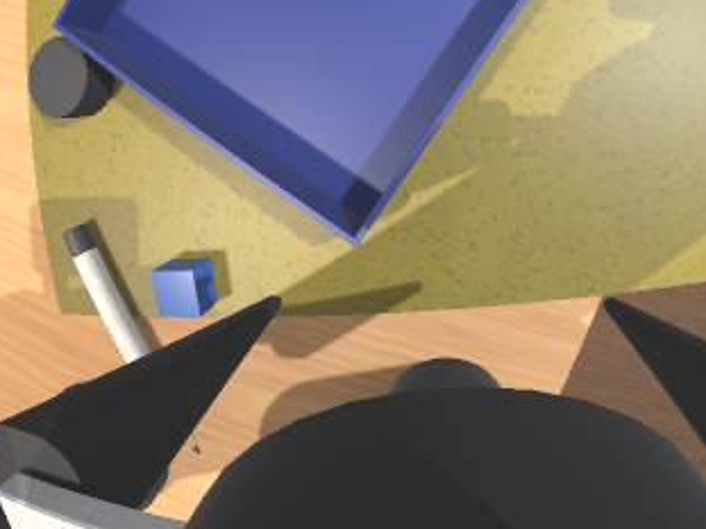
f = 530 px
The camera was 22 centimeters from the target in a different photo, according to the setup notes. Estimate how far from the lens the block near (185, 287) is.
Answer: Maybe 24.2 centimeters.
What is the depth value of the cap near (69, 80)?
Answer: 22 centimeters.
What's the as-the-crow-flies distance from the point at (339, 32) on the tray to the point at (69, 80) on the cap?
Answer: 13.4 centimeters
